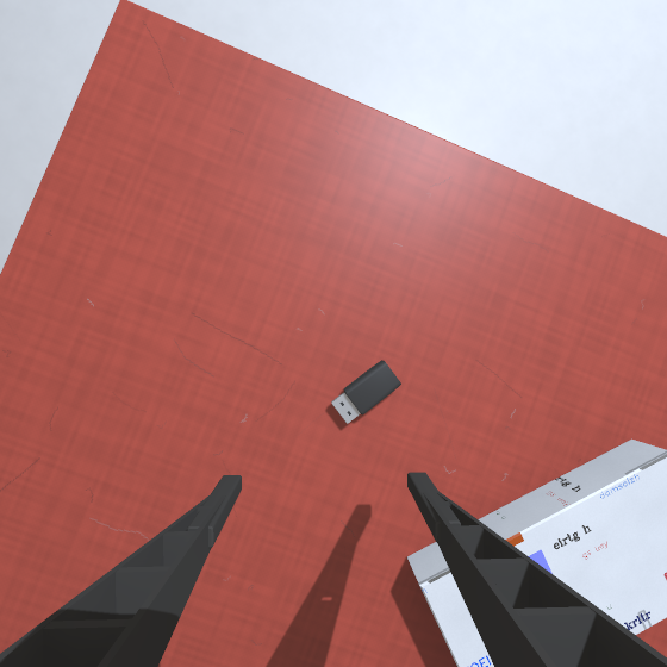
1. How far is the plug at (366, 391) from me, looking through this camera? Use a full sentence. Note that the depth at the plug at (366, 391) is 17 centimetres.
The plug at (366, 391) is at a depth of 17 centimetres.
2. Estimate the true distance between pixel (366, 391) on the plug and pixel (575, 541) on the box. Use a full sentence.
The direct distance between pixel (366, 391) on the plug and pixel (575, 541) on the box works out to 12.5 centimetres.
